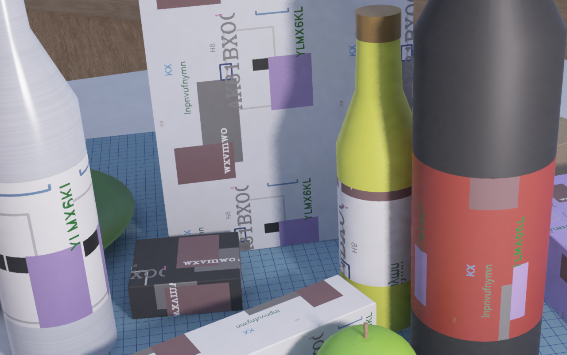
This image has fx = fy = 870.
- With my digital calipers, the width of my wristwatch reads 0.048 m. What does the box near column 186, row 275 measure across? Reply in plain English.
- I'd say 0.085 m.
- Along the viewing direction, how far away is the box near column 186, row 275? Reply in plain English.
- That's 0.668 m.
